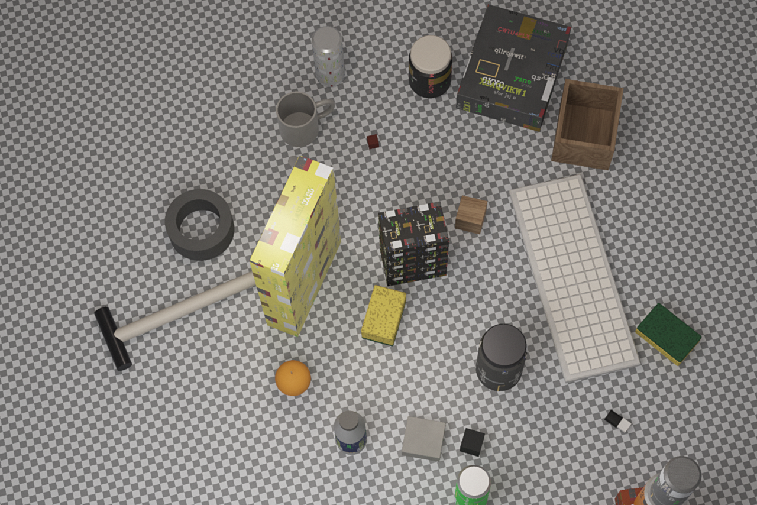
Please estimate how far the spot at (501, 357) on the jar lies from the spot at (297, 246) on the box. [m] 0.38 meters
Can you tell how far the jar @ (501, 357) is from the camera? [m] 2.33 meters
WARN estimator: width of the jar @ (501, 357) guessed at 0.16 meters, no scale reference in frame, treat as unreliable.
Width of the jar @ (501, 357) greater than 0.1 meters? No
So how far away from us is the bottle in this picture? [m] 2.32 meters
